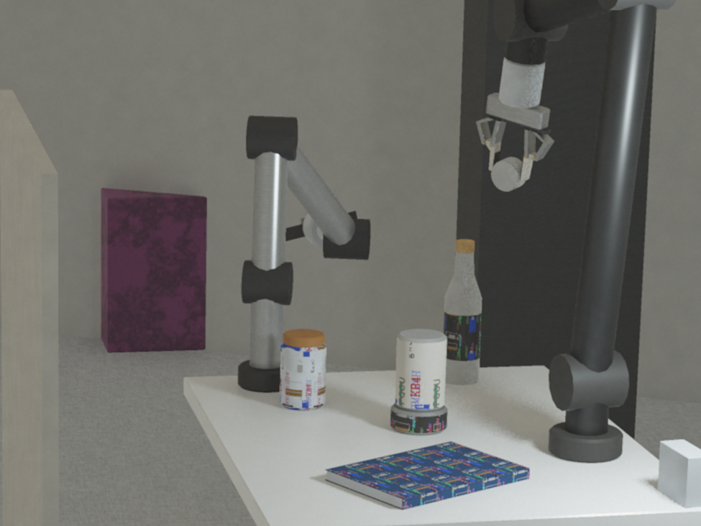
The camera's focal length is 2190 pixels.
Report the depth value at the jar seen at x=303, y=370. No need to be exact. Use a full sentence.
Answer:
Seen from the camera, the jar seen at x=303, y=370 lies at a depth of 3.3 meters.
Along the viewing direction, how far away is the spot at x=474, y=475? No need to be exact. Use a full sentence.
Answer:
The camera depth at the spot at x=474, y=475 is 3 meters.
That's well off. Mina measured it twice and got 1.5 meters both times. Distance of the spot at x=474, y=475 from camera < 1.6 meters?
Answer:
Yes
